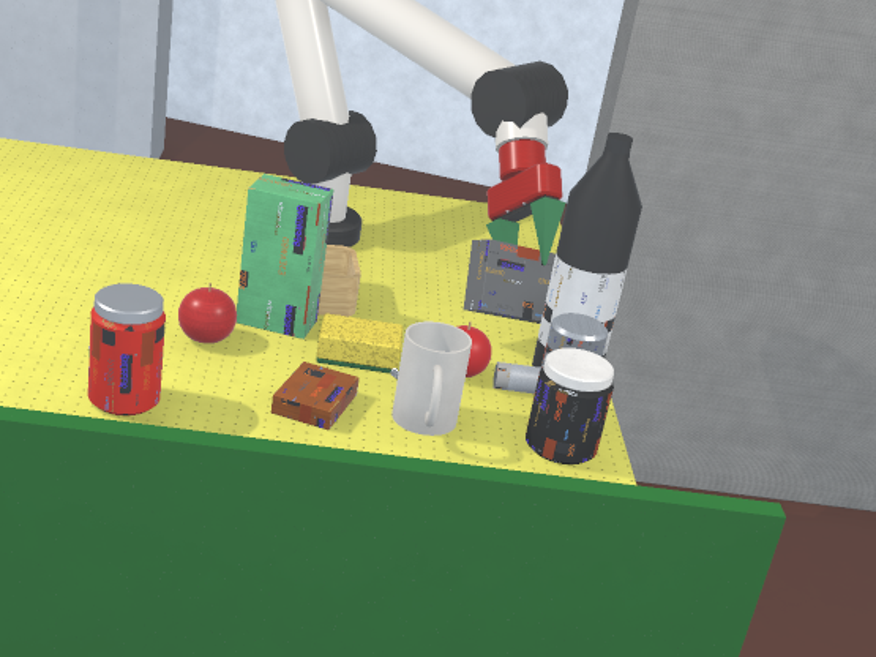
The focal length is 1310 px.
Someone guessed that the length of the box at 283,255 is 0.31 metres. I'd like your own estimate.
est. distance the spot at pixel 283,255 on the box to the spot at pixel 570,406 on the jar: 0.41 metres.
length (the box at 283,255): 0.19 metres.
